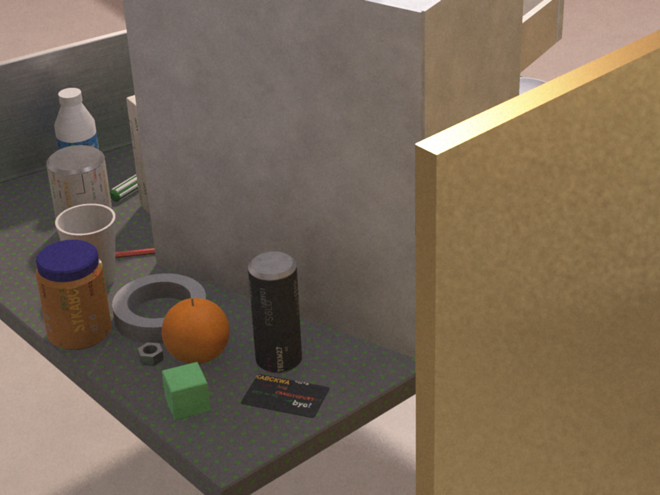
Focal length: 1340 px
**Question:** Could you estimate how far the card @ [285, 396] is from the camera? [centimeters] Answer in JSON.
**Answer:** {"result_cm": 146.5}

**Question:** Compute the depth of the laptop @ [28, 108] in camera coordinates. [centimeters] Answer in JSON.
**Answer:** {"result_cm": 182.5}

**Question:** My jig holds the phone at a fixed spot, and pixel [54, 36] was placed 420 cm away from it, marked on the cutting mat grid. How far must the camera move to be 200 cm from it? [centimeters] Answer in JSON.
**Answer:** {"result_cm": 220}

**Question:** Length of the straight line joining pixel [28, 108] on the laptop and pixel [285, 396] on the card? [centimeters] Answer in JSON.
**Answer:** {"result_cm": 61.7}

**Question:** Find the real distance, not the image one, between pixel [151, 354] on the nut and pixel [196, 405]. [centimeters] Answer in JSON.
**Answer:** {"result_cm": 10.9}

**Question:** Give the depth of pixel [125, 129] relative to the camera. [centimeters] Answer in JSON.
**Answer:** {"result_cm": 193.1}

